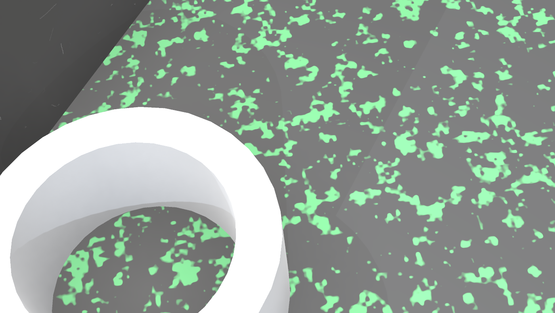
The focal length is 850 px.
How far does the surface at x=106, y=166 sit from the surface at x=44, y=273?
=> ~4.6 centimeters
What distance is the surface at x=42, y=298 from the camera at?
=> Looks like 31.3 centimeters.
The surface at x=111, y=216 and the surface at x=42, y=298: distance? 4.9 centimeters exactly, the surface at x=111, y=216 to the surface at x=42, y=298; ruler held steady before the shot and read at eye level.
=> From what you told me, 4.9 centimeters.
